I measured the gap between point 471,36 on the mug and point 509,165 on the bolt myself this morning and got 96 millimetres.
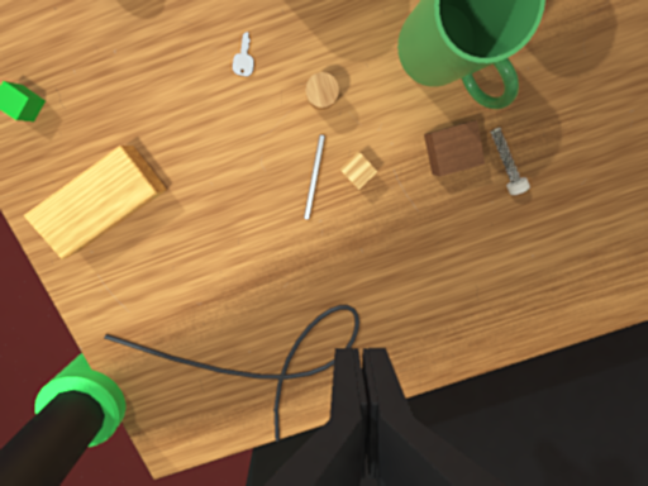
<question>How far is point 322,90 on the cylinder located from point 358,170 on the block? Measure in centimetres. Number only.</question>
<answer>6</answer>
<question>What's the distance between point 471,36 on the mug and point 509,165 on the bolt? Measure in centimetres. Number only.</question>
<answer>9.6</answer>
